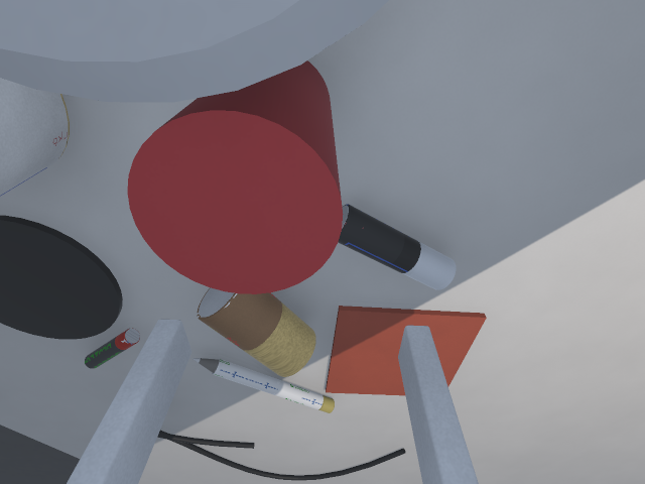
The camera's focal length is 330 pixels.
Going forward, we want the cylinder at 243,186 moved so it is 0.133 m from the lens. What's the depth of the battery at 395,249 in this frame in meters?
0.155
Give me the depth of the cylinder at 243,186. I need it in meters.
0.061
